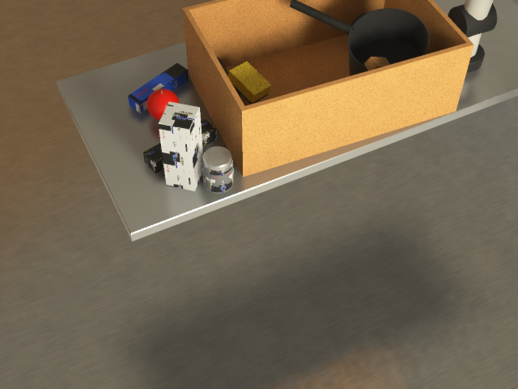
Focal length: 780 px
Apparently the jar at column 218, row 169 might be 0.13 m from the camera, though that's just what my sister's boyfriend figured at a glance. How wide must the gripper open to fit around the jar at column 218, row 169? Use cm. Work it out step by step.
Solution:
Depth ≈ 180.2 cm
Endpoints: (202, 170), (232, 169)
Apparent size = √((232 - 202)² + (170 - 169)²) = 30 px
Actual size = depth × apparent size / focal length = 180.2 × 30 / 780 = 6.9 cm
